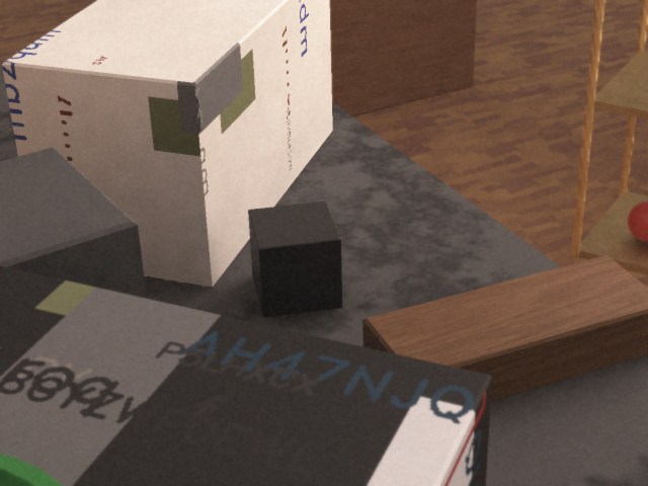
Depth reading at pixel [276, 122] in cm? 42.8 cm
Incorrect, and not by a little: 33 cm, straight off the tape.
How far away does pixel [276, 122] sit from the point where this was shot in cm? 33 cm
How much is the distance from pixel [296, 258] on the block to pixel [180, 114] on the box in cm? 4.5 cm
